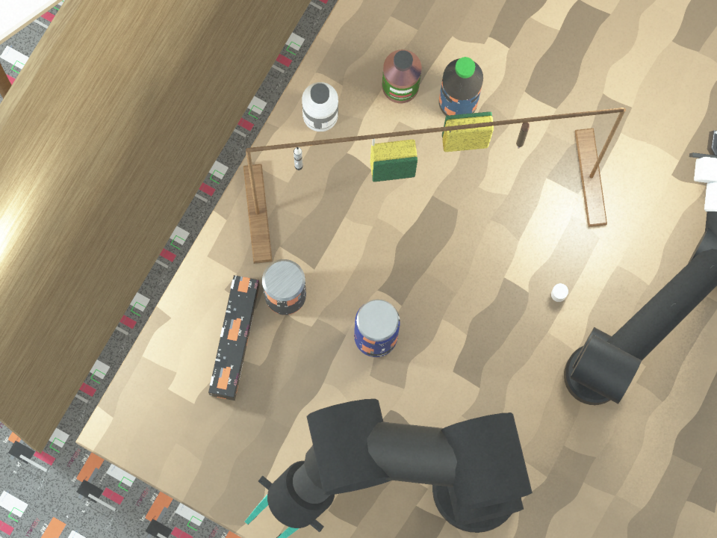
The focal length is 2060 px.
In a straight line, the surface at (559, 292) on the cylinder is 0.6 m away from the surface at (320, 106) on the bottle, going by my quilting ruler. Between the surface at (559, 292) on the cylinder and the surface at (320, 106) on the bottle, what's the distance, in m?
0.6 m

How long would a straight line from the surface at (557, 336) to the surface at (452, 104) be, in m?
0.51 m

